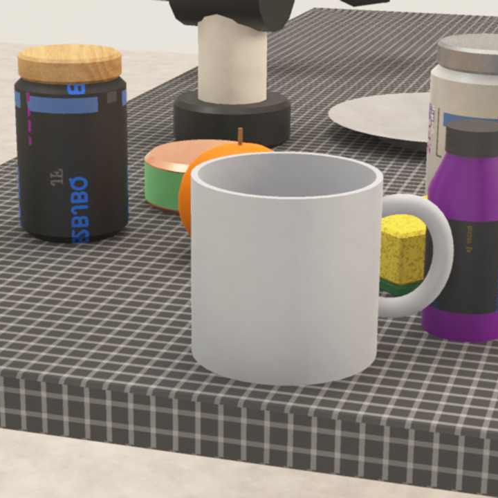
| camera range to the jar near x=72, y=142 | 82 cm |
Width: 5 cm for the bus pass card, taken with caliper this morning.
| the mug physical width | 13 cm |
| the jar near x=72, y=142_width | 7 cm |
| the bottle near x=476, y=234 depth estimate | 68 cm |
